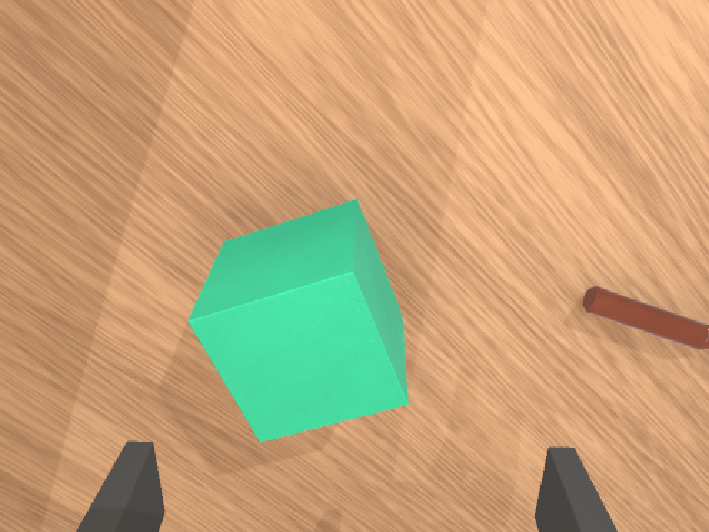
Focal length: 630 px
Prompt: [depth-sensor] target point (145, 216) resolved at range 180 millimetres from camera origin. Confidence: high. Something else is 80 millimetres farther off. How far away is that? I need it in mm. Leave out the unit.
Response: 260

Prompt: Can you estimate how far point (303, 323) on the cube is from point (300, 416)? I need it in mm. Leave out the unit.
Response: 29

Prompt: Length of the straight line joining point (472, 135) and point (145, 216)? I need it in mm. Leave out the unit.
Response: 94

